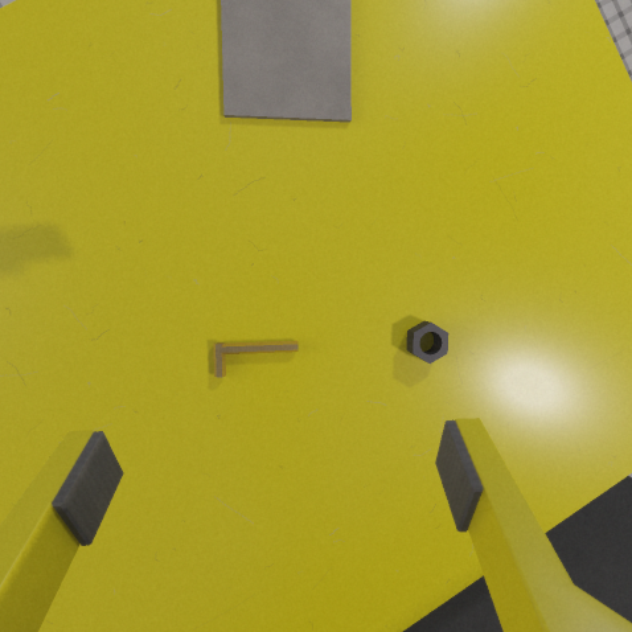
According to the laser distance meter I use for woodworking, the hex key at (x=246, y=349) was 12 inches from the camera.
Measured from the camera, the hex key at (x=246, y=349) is 12 inches away.
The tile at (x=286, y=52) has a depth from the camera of 11.5 inches.
